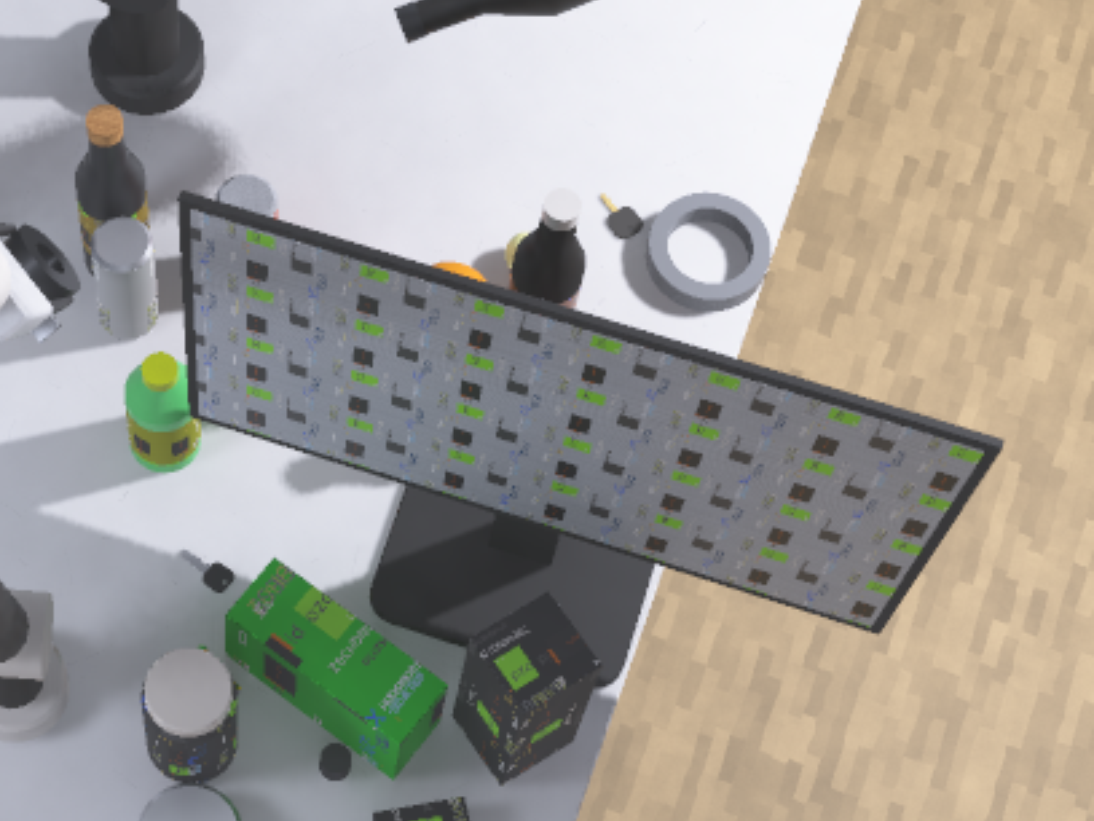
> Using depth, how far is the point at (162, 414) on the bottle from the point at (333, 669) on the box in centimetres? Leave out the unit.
26
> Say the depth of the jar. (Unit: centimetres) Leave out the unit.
194
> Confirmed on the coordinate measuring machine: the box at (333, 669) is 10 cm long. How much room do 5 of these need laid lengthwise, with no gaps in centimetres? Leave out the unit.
50
